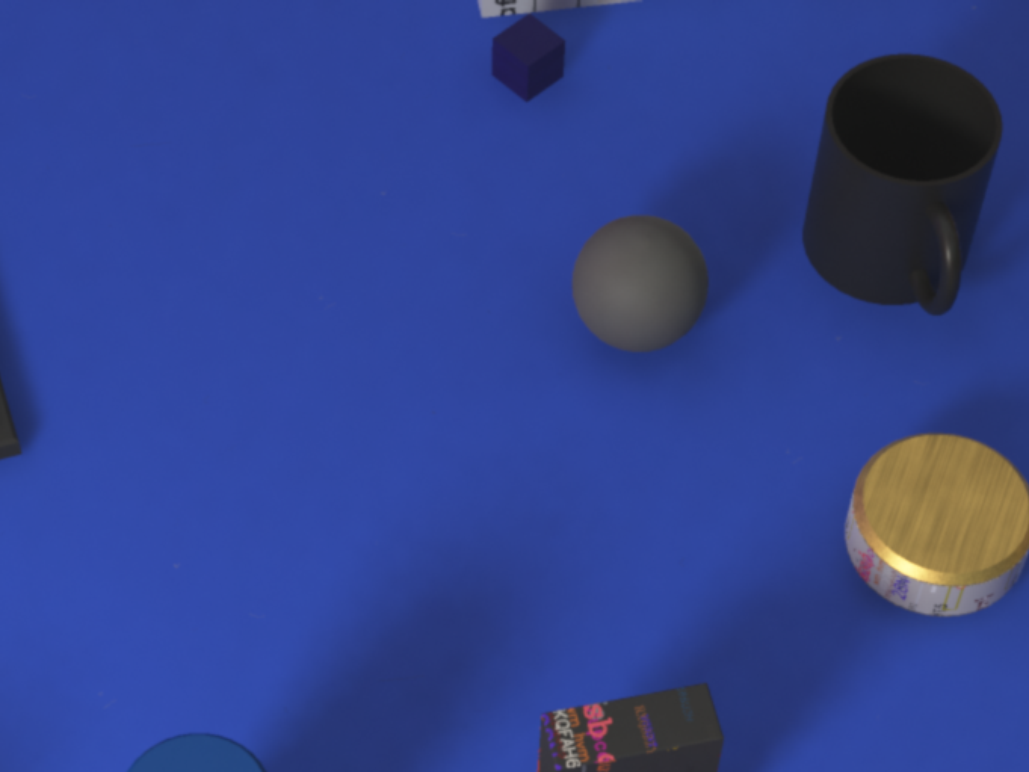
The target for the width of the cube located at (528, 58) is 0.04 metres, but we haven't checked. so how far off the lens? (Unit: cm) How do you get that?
Actual size ≈ 4.0 cm
Endpoints: (498, 33), (556, 80)
Size in the image = √((556 - 498)² + (80 - 33)²) = 75 px
Focal length ≈ 2460 px
Depth = focal length · actual size / size in the image = 2460 · 4.0 / 75 = 131.2 cm
